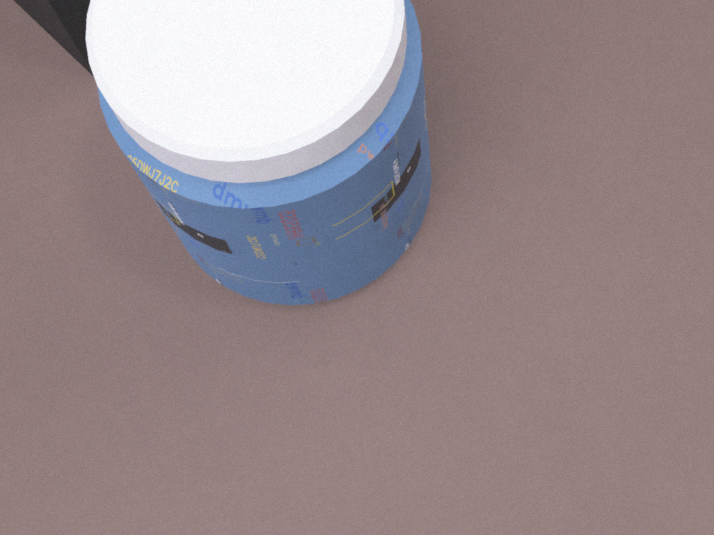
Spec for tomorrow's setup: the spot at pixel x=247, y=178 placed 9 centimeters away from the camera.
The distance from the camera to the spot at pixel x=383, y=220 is 29.2 centimeters.
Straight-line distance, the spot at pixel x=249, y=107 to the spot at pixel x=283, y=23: 2.1 centimeters.
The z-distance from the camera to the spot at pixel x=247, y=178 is 25 centimeters.
